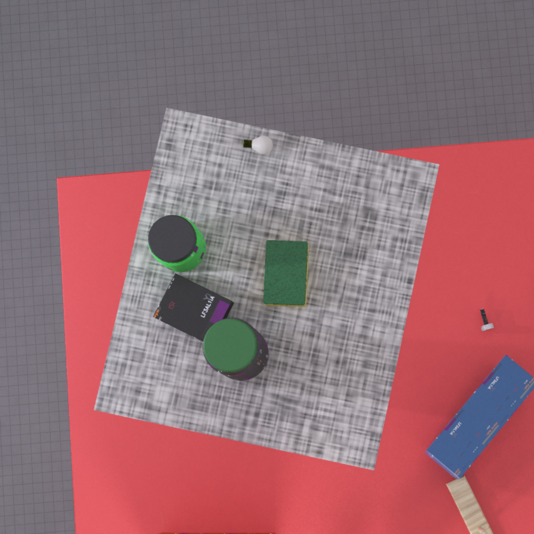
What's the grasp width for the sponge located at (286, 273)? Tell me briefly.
0.06m wide.
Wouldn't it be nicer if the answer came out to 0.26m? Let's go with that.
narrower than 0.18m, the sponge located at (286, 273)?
Yes
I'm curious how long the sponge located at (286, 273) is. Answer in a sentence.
I make the sponge located at (286, 273) about 0.1m.
